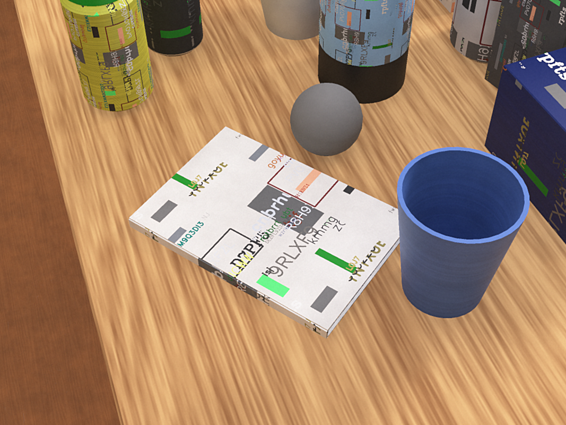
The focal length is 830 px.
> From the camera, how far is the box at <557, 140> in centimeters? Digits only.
57.4
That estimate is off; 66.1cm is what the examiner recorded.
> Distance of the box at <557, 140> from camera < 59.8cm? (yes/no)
no
